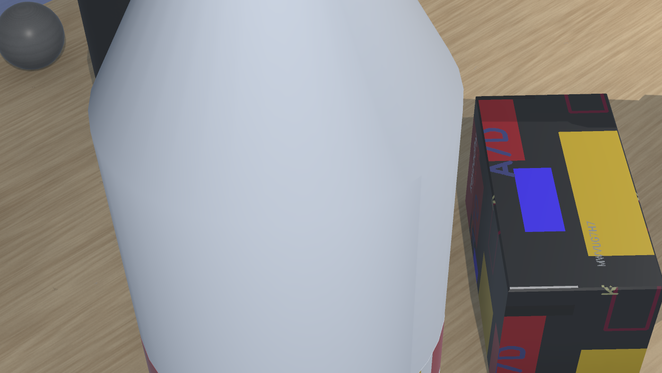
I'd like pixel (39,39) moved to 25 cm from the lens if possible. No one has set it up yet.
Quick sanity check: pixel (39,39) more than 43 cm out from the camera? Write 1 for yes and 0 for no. 1
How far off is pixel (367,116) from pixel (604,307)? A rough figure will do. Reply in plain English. The vector from pixel (604,307) to pixel (367,116) has a length of 23 cm.
